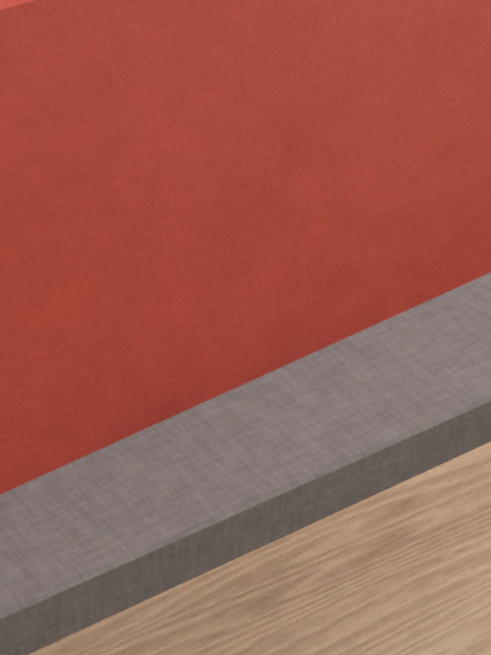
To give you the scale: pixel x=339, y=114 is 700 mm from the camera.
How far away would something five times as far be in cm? 350cm
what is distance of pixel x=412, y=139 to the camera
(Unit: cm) 74.1cm
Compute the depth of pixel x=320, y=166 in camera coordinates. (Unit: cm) 70.8cm
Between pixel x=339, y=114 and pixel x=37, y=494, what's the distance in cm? 21.3cm
